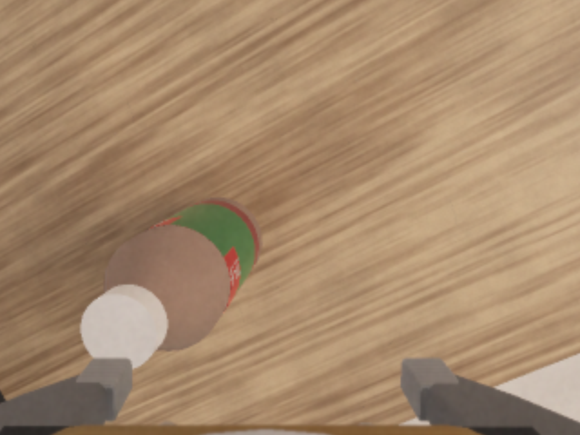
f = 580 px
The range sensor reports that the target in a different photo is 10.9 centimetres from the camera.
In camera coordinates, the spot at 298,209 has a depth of 37.2 centimetres.
